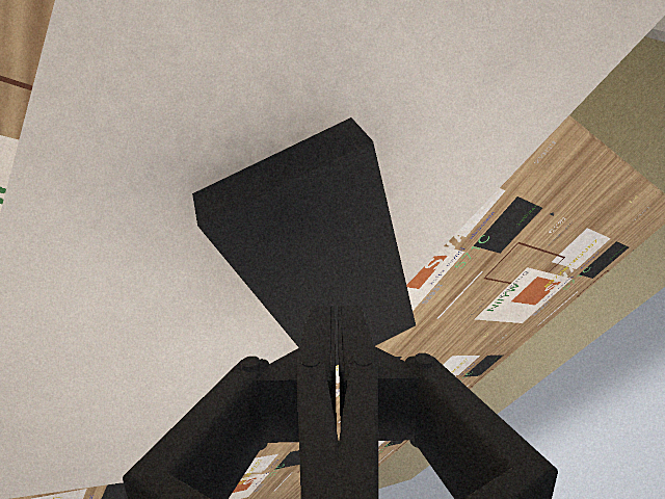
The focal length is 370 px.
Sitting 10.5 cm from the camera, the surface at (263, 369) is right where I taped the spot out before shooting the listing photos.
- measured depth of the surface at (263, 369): 10.5 cm
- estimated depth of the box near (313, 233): 23.1 cm
